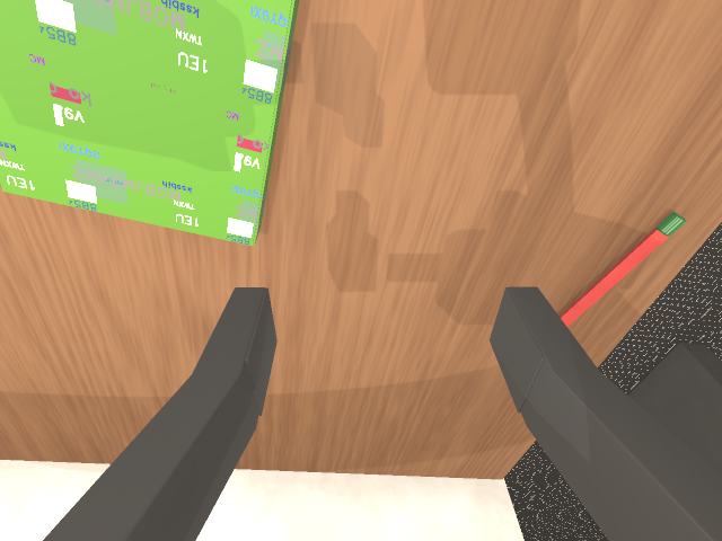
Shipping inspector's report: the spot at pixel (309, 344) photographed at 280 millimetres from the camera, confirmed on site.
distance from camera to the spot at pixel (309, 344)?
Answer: 280 millimetres
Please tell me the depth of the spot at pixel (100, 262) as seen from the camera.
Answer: 228 millimetres
